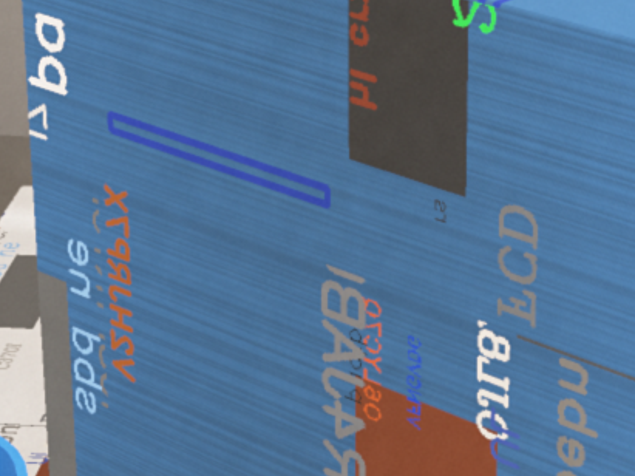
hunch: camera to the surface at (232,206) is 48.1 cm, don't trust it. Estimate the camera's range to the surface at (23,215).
Roughly 113.8 cm.
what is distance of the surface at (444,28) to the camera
The depth is 50.6 cm.
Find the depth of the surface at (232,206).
It's 56.6 cm away.
